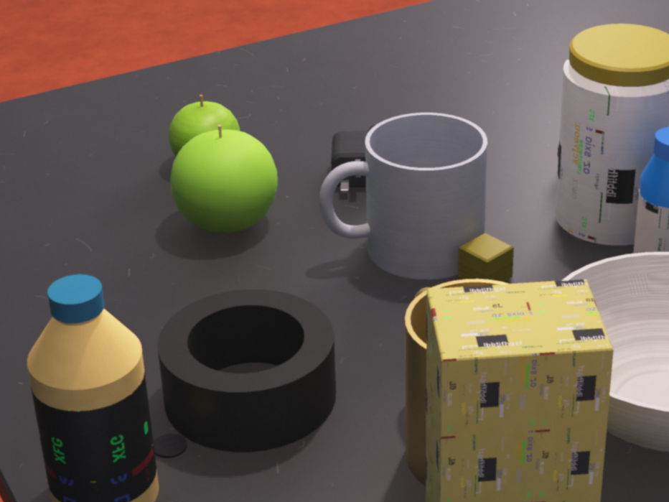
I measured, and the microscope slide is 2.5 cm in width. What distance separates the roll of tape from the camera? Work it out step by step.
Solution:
True span ≈ 11.1 cm
Edge pixels: (161, 379), (335, 362)
Span in pixels = sqrt((335 - 161)^2 + (379 - 362)^2) = 175 px
Focal length ≈ 1480 px
Distance from the camera = focal length * true span / span in pixels = 1480 * 11.1 / 175 = 93.9 cm
